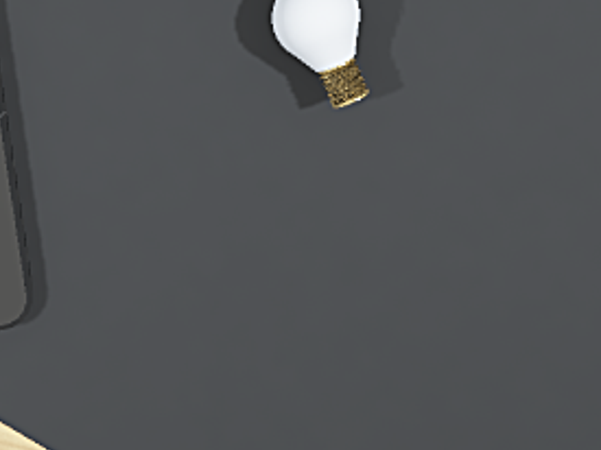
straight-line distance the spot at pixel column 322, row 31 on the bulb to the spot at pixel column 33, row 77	3.5 inches.
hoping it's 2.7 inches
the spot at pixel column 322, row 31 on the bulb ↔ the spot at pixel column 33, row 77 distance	3.5 inches.
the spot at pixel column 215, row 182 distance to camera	14.9 inches.
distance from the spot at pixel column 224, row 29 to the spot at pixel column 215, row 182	1.9 inches.
